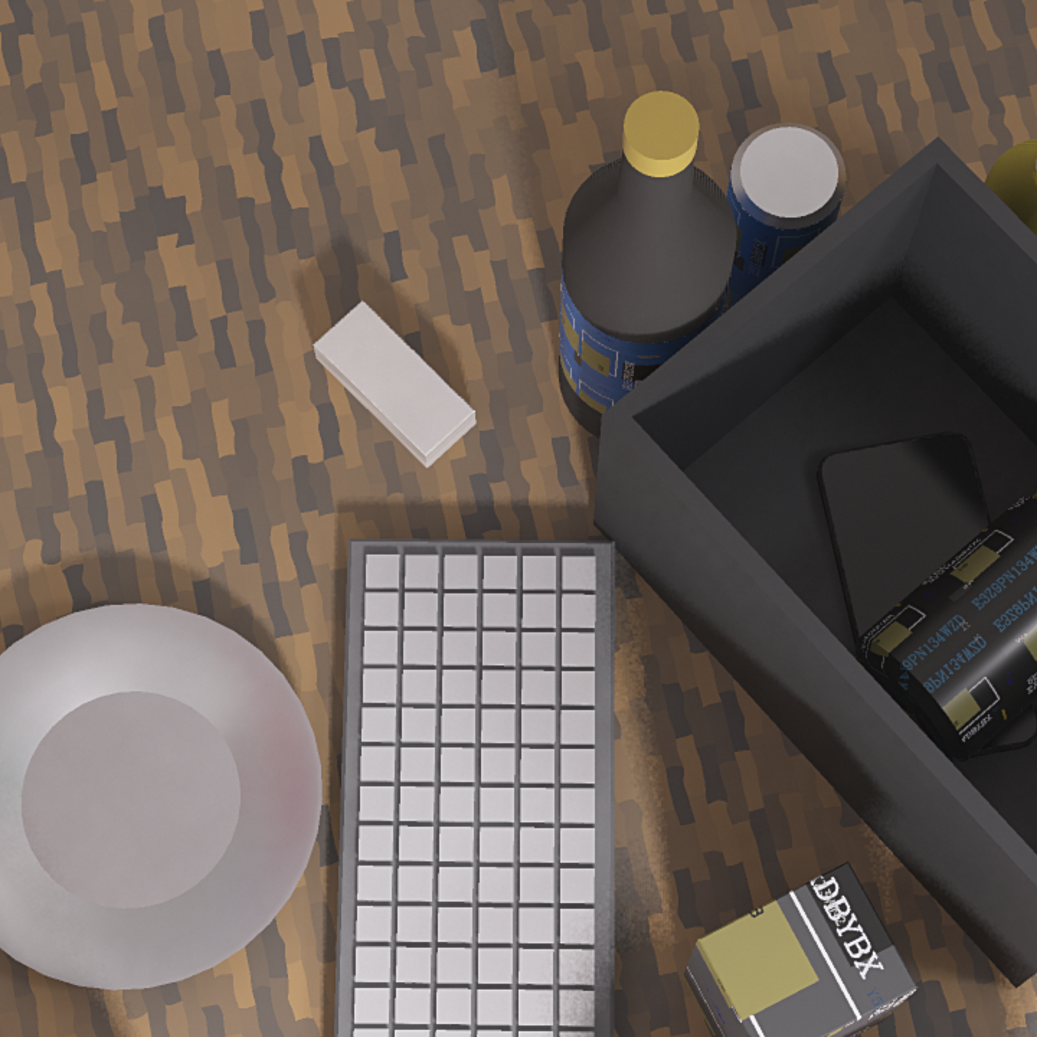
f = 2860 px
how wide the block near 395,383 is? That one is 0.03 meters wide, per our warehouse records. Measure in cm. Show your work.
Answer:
Actual size ≈ 3.0 cm, as given
No estimate is needed, so the answer is 3.0 cm.
